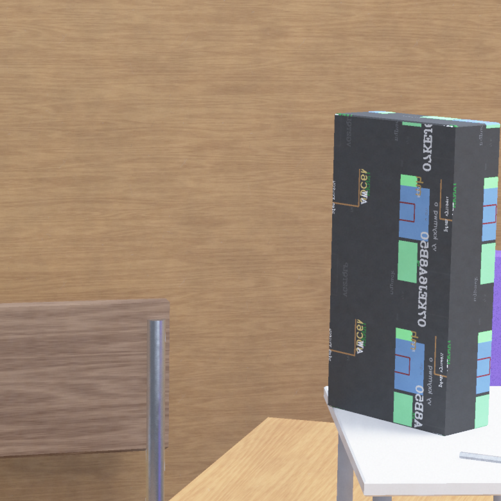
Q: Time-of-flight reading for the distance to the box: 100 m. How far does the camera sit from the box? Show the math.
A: 100 m can't be right, so I'll go by the picture.
Real size ~ 17.4 cm
Opposite edges: (405, 425), (417, 115)
Apparent size = sqrt((417 - 405)**2 + (425 - 115)**2) = 310 px
Focal length ~ 1800 px
Depth = focal length * real size / apparent size = 1800 * 17.4 / 310 = 101.0 cm
